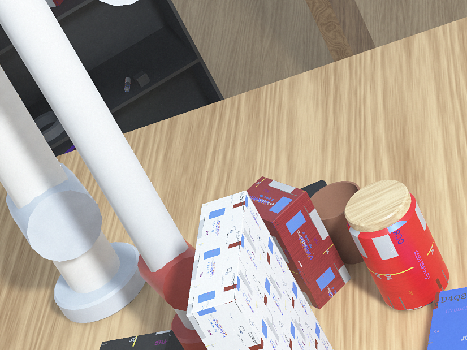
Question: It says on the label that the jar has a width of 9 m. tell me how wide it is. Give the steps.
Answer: 9 m can't be right, so I'll go by the picture.
Distance from the camera ≈ 168.3 cm
Edge pixels: (364, 261), (428, 229)
Span in the image = sqrt((428 - 364)^2 + (261 - 229)^2) = 72 px
Focal length ≈ 1380 px
Physical span = distance from the camera * span in the image / focal length = 168.3 * 72 / 1380 = 8.8 cm
